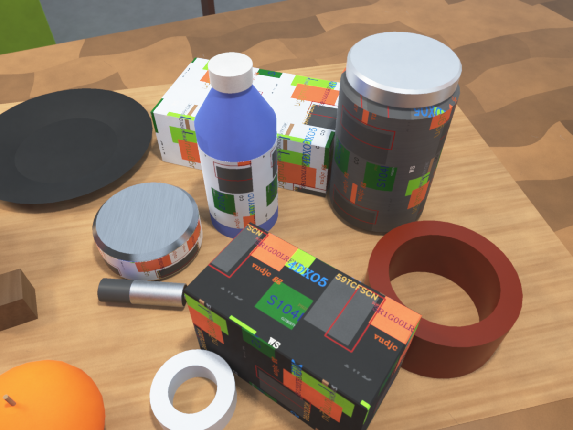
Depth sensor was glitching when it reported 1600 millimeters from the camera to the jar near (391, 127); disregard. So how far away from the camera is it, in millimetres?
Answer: 335 millimeters.
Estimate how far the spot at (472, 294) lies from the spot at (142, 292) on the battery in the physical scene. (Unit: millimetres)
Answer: 254 millimeters.
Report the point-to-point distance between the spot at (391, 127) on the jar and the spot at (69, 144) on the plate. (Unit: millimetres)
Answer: 337 millimeters.
